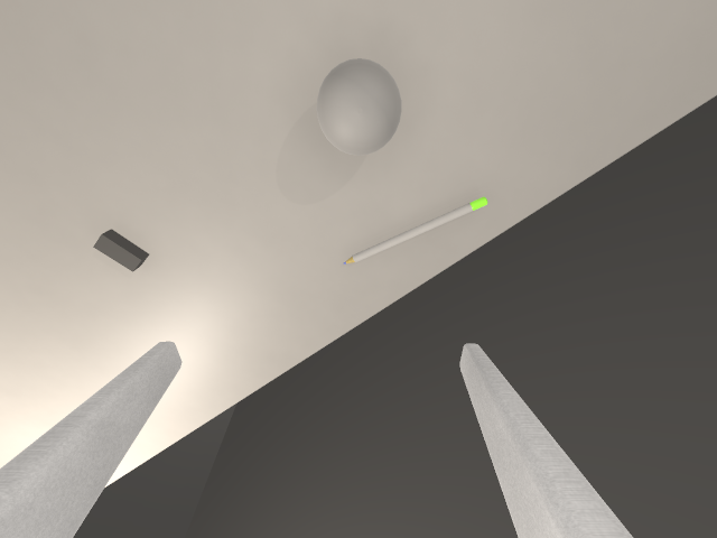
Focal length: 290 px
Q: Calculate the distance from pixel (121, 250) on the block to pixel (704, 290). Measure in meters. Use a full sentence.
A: The 3D distance between pixel (121, 250) on the block and pixel (704, 290) comes to 0.74 metres.
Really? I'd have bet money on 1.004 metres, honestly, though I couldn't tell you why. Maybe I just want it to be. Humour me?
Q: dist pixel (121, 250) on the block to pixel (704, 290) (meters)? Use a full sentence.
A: The direct distance between pixel (121, 250) on the block and pixel (704, 290) works out to 0.74 metres.
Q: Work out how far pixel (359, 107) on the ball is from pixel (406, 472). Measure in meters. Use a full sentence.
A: The straight-line distance between pixel (359, 107) on the ball and pixel (406, 472) is 0.601 metres.
